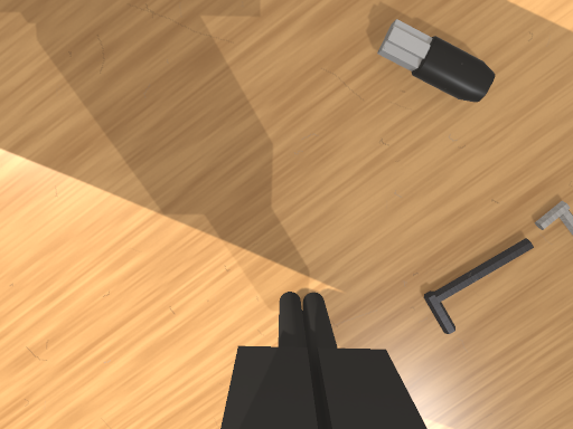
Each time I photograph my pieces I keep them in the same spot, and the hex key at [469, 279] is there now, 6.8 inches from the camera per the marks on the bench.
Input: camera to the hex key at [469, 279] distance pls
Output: 6.8 inches
